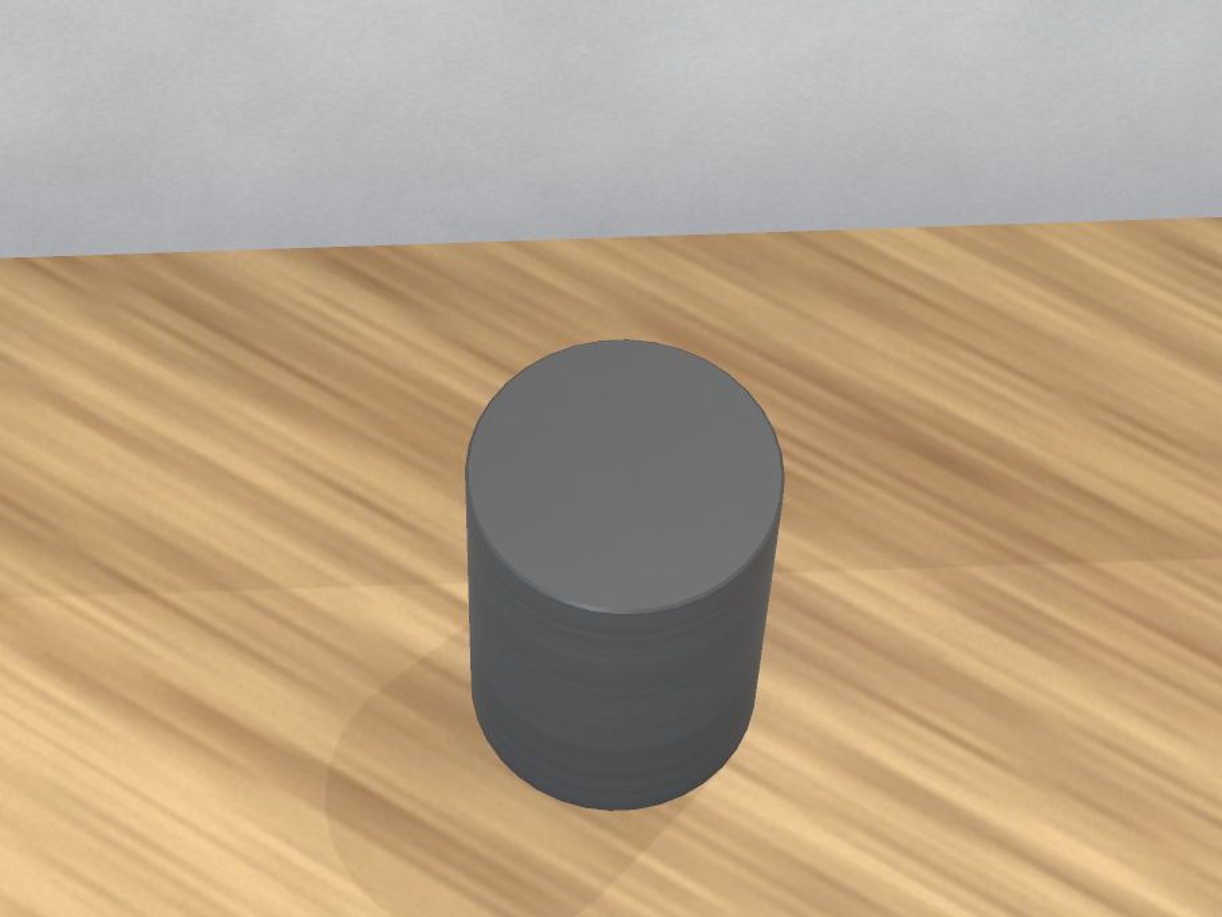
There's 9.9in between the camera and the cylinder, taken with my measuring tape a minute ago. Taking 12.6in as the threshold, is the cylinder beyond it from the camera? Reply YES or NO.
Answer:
NO
